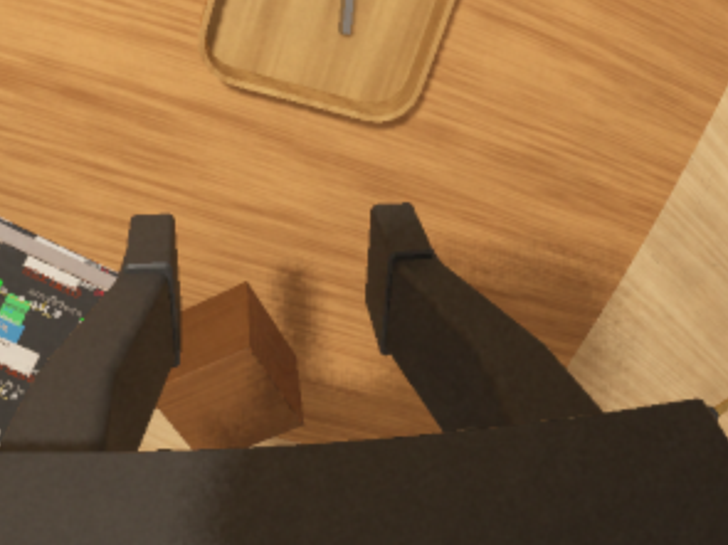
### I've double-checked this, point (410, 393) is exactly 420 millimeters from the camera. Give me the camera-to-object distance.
You said it's 420 millimeters.

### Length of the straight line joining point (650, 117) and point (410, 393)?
It comes to 181 millimeters.

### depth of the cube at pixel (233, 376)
It's 333 millimeters away.

